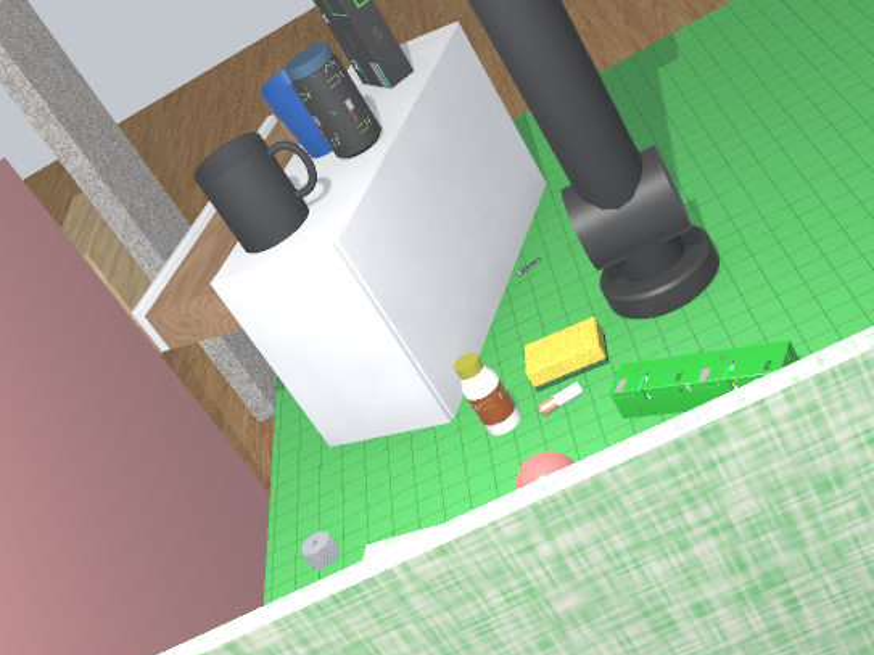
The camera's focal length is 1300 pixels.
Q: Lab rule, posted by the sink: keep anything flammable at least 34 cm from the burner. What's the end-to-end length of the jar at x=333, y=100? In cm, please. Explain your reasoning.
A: Distance from the camera ≈ 151.5 cm
Edge pixels: (303, 52), (363, 150)
Apparent span = √((363 - 303)² + (150 - 52)²) = 115 px
True span = distance from the camera · apparent span / focal length = 151.5 · 115 / 1300 = 13.4 cm
